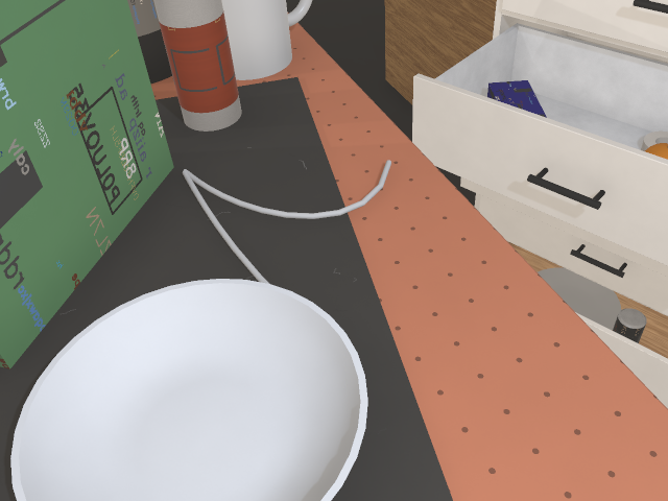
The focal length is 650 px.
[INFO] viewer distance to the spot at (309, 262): 360 millimetres.
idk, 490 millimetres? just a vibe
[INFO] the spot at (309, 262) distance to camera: 360 millimetres.
